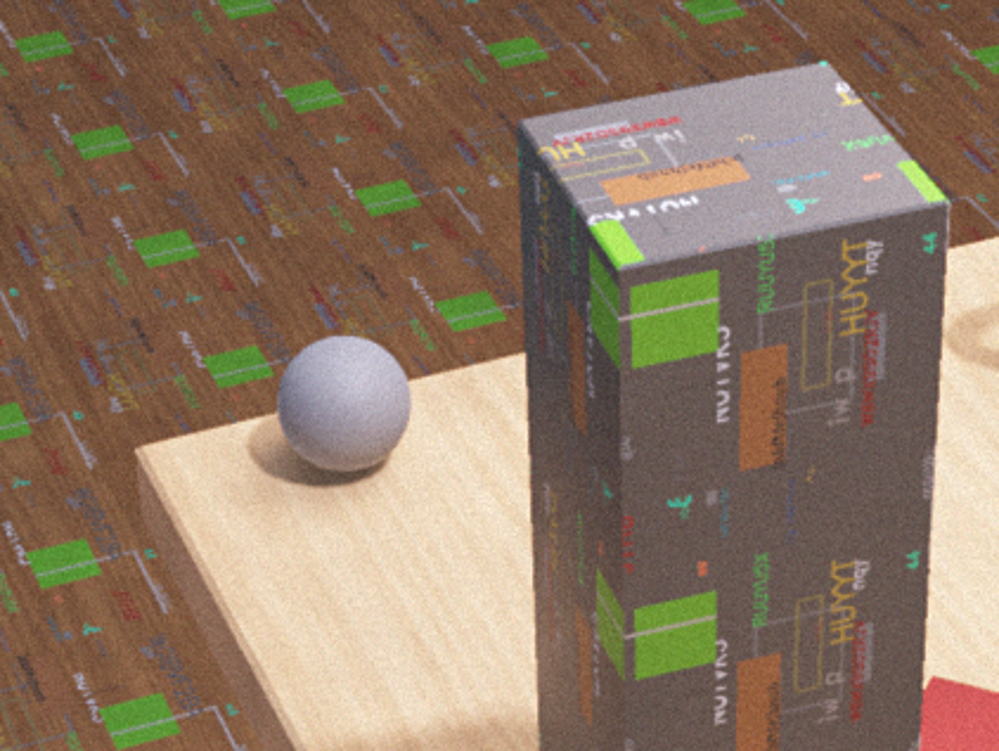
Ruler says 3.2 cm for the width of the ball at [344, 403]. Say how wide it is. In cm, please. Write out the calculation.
Actual size ≈ 3.2 cm (given)
No estimate is needed, so the answer is 3.2 cm.
